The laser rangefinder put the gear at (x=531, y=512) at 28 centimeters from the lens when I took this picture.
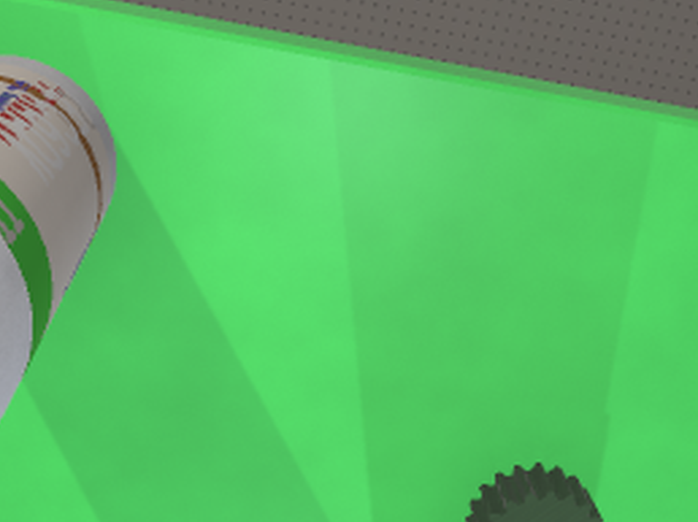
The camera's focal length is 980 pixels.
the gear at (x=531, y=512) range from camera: 28 centimeters
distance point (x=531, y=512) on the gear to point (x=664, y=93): 73 centimeters
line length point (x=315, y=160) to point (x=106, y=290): 7 centimeters
